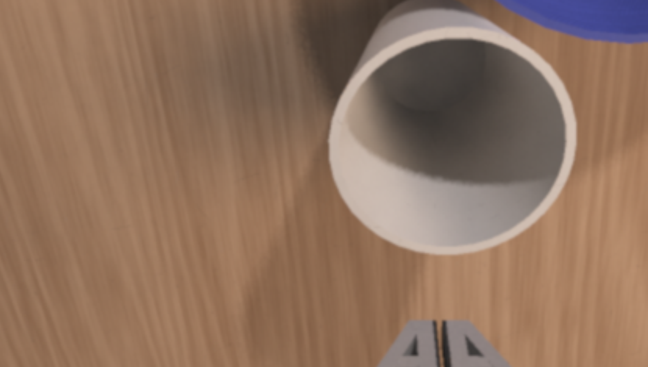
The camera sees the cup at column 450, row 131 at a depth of 0.281 m.
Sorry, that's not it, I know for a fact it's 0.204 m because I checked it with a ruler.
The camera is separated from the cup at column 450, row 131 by 0.204 m.
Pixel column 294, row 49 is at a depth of 0.215 m.
